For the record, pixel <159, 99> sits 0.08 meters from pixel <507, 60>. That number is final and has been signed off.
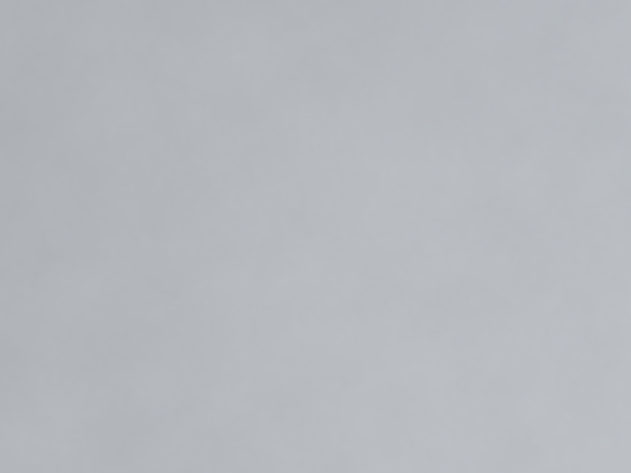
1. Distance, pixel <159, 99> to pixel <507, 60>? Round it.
0.08 meters.
